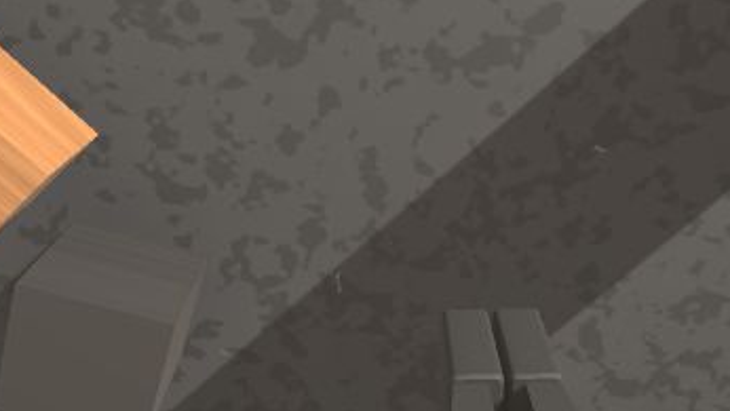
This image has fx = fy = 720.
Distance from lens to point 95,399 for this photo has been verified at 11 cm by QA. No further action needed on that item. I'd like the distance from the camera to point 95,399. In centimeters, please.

11 cm

